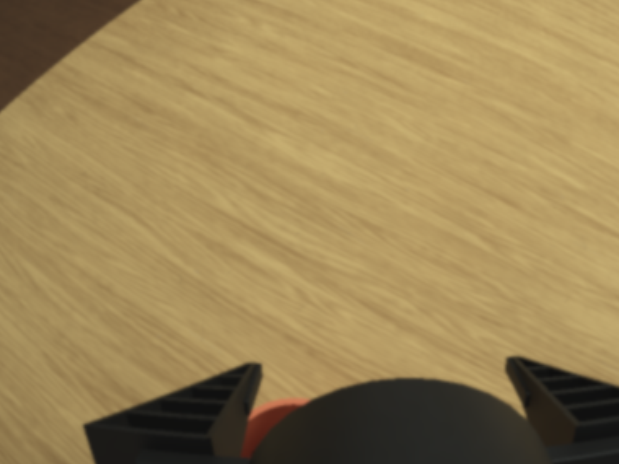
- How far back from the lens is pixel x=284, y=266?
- 35.6cm
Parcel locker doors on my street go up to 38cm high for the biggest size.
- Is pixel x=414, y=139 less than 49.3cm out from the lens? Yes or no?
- Yes
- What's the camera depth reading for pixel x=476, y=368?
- 31.9cm
